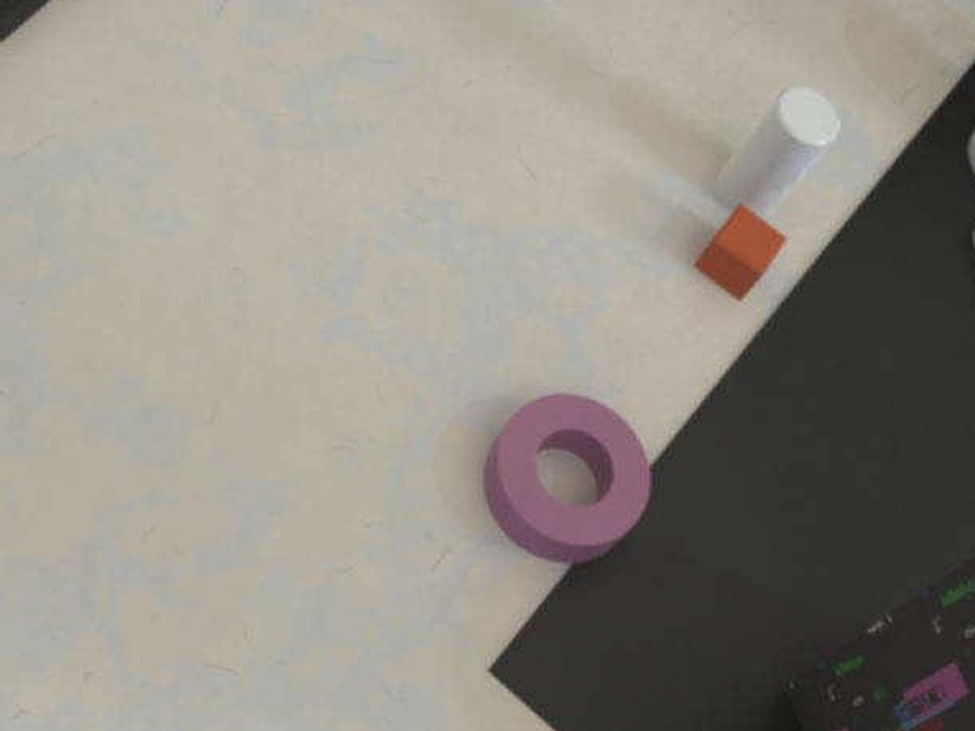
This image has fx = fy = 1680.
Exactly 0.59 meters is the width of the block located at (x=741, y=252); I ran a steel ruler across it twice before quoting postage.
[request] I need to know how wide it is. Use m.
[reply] 0.59 meters can't be right. It looks like about 0.025 meters.
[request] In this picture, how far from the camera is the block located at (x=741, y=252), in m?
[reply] 0.723 meters
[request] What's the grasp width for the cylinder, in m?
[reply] 0.029 meters
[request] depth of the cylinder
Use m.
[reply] 0.727 meters
